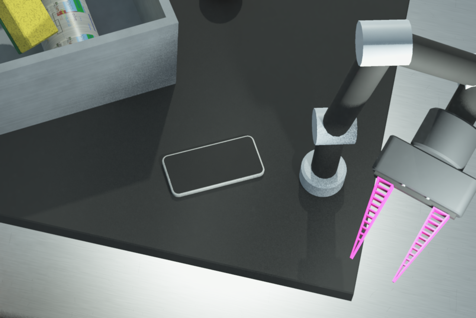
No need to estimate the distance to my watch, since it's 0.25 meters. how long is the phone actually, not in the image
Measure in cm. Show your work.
Distance from the camera ≈ 210.0 cm
Opposite edges: (167, 177), (259, 154)
Size in the image = √((259 - 167)² + (177 - 154)²) = 95 px
Focal length ≈ 1400 px
Real size = distance from the camera · size in the image / focal length = 210.0 · 95 / 1400 = 14.2 cm
